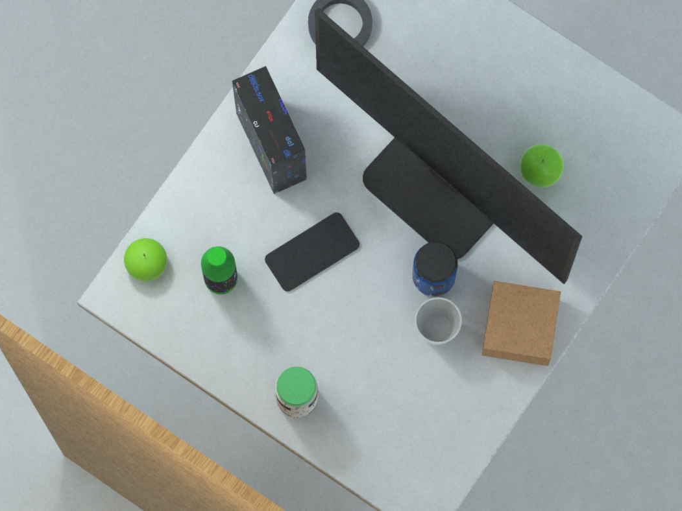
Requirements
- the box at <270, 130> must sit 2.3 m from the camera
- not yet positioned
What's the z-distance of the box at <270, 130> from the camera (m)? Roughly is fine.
5 m

